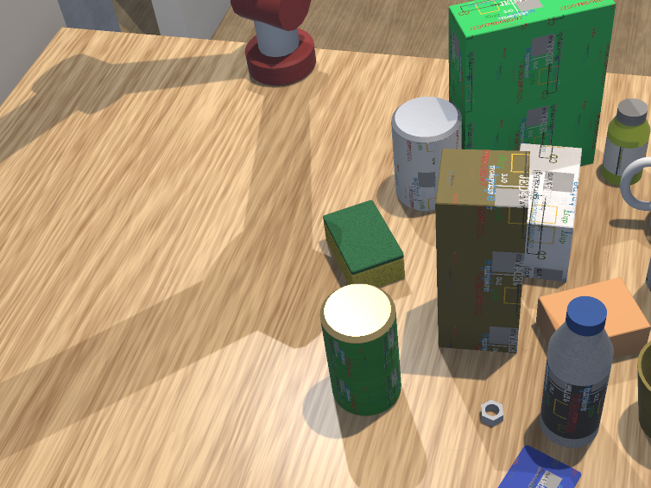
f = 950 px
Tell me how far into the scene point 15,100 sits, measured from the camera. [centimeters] About 128.8 centimetres.
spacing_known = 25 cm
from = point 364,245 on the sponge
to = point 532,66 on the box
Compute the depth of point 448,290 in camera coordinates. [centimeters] About 87.8 centimetres.
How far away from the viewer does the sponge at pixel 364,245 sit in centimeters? About 99.4 centimetres.
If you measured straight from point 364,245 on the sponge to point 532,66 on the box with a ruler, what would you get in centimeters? 25 centimetres.
